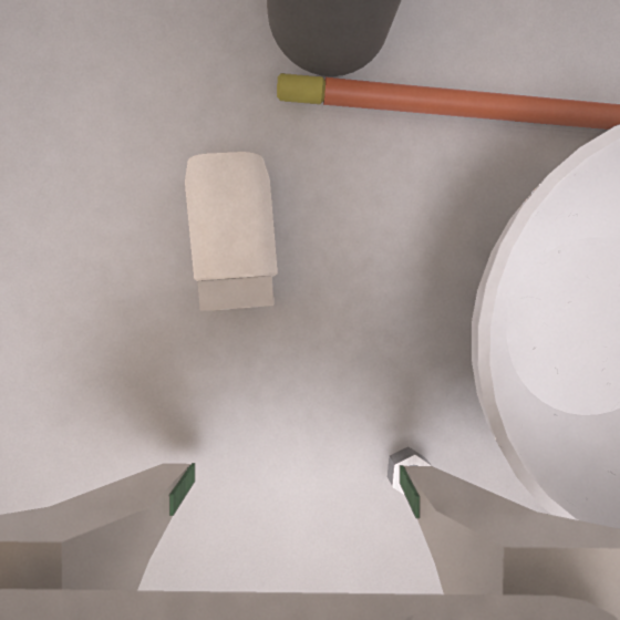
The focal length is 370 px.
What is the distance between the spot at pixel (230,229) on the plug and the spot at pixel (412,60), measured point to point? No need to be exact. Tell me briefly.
Close to 8 cm.

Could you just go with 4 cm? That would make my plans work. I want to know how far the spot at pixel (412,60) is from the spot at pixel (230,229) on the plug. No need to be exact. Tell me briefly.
My estimate is 8 cm.

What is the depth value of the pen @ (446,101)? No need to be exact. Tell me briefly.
Somewhere near 11 cm.

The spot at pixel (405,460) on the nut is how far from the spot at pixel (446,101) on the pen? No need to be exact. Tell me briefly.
Close to 11 cm.

